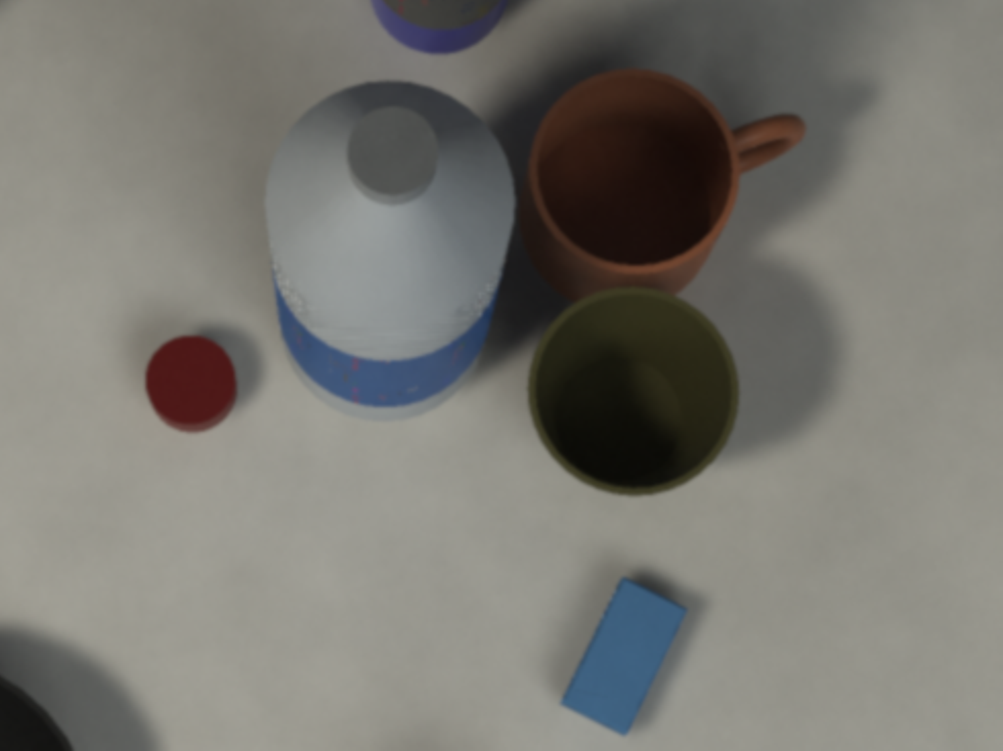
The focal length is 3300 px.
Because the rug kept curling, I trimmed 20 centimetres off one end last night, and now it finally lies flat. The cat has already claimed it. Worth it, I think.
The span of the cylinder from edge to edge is 4 centimetres.
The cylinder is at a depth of 136 centimetres.
